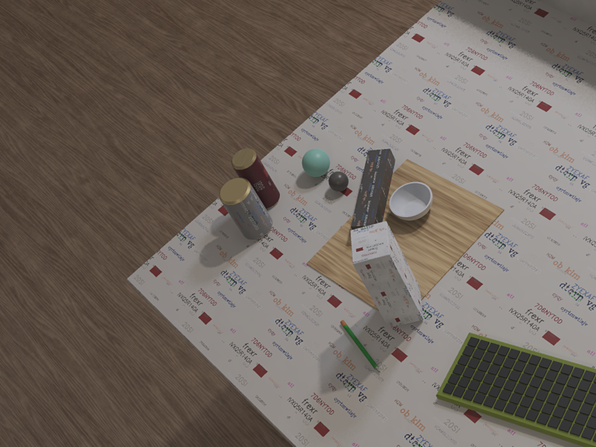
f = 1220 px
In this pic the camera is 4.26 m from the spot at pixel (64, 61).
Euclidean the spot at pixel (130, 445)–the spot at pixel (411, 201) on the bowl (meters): 1.2
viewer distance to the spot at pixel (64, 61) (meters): 4.26
